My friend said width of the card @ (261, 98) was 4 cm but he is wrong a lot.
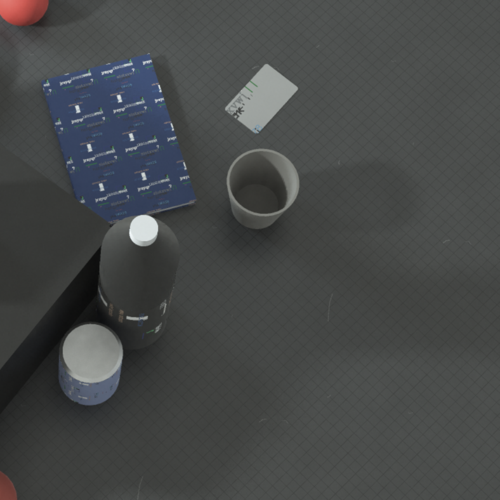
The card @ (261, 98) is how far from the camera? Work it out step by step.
True span ≈ 5.4 cm
Edge pixels: (246, 84), (276, 112)
Apparent span = sqrt((276 - 246)^2 + (112 - 84)^2) = 41 px
Focal length ≈ 1840 px
Depth = focal length * true span / apparent span = 1840 * 5.4 / 41 = 242.3 cm
